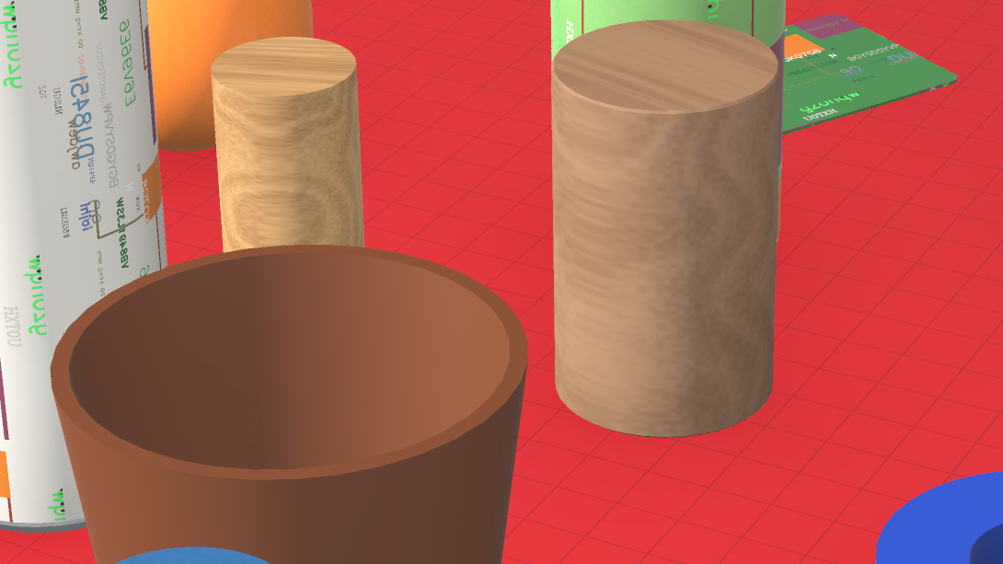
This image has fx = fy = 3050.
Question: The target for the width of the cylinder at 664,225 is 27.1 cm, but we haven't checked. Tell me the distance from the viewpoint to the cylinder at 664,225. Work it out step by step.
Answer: Actual size ≈ 4.6 cm
Opposite edges: (553, 228), (776, 228)
Apparent size = 776 − 553 = 223 px
Depth = focal length × actual size ÷ apparent size = 3050 × 4.6 ÷ 223 = 62.9 cm
